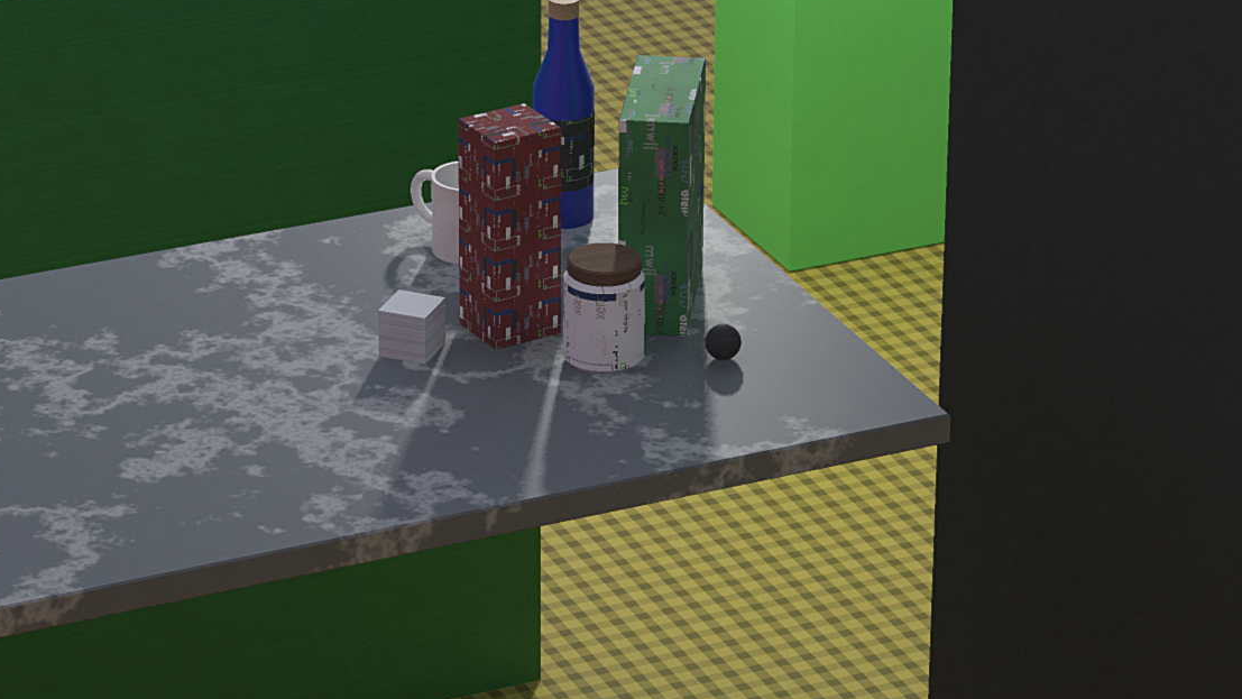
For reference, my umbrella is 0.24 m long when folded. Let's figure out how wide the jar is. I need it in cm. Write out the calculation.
Depth ≈ 485.6 cm
Opposite edges: (563, 308), (643, 308)
Size in pixels = 643 − 563 = 80 px
Focal length ≈ 5290 px
True size = depth × size in pixels / focal length = 485.6 × 80 / 5290 = 7.3 cm
